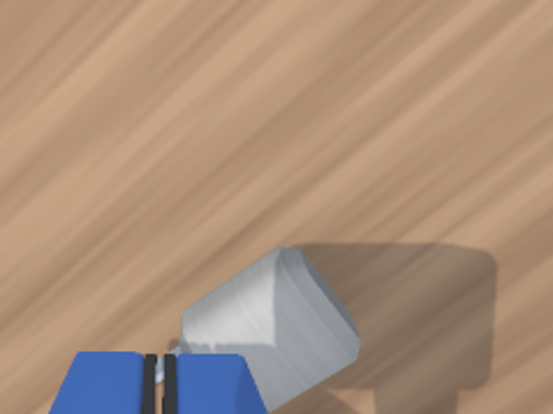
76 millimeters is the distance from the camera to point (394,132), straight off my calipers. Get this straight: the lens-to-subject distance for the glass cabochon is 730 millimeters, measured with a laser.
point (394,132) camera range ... 76 millimeters
